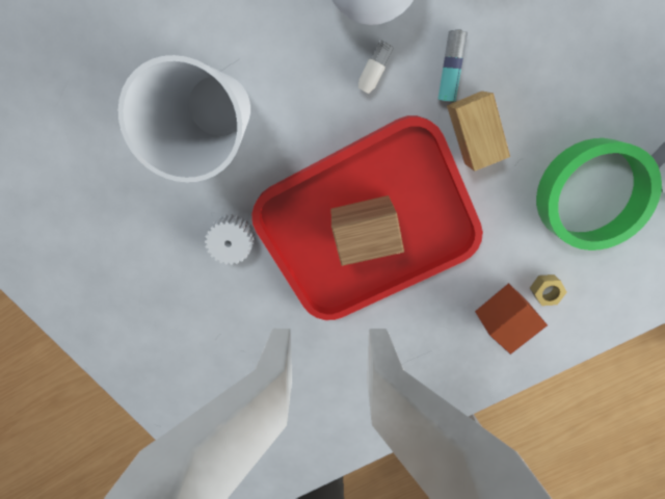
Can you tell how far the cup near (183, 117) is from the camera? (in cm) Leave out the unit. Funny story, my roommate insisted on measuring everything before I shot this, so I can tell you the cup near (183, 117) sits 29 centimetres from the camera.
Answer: 29
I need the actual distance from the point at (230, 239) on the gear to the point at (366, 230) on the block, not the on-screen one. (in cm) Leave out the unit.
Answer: 9.8
